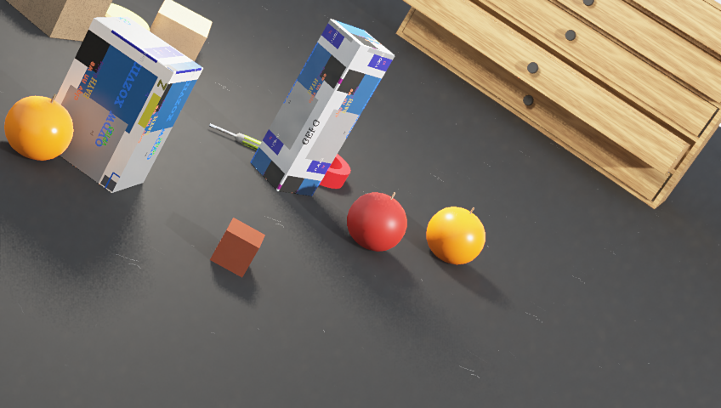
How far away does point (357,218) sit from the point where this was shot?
52.8 in
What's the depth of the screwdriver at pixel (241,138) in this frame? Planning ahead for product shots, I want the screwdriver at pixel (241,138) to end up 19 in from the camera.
57.4 in
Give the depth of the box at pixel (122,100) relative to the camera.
43.3 in
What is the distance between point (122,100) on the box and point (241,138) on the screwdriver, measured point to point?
14.5 in
